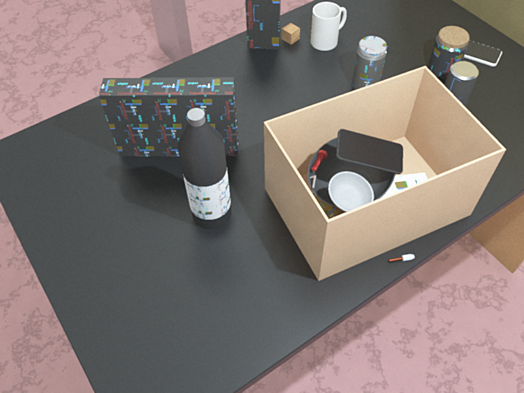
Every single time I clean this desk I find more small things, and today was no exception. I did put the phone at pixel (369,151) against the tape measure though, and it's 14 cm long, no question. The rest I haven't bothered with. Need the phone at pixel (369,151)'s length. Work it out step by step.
Real size = 14.0 cm (from the question)
So the length is 14.0 cm.
